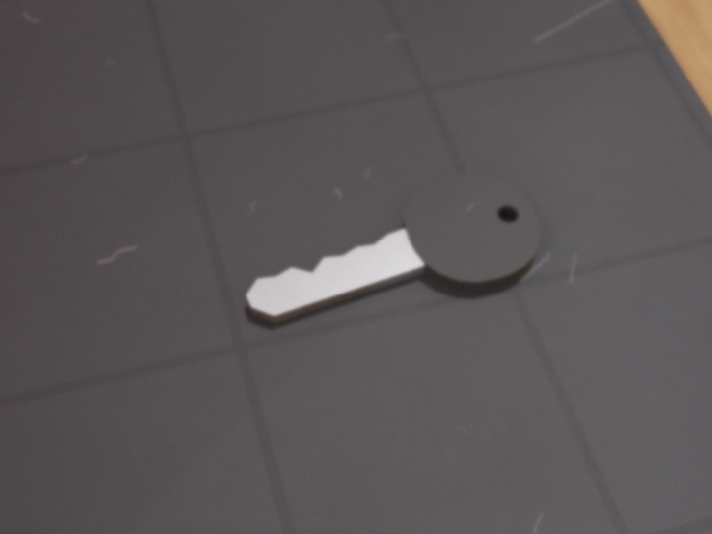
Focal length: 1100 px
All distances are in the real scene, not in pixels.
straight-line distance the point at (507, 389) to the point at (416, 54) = 8.1 centimeters
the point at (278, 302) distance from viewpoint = 19.4 centimeters
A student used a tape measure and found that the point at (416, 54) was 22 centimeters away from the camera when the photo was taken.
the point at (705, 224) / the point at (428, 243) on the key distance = 5 centimeters
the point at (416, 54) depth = 22 centimeters
